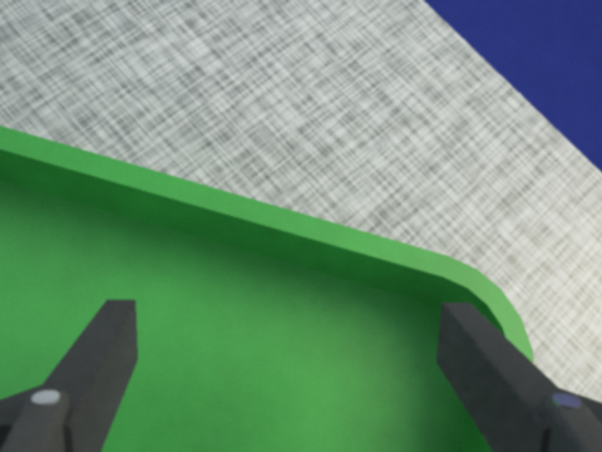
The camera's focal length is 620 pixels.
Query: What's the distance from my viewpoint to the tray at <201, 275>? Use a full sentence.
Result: The depth at the tray at <201, 275> is 21.4cm.
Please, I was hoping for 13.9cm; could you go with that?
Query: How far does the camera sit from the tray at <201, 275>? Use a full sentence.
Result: The range from the camera to the tray at <201, 275> is 21.4cm.
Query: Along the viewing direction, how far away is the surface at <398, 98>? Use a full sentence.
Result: Measured from the camera, the surface at <398, 98> is 26.1cm away.
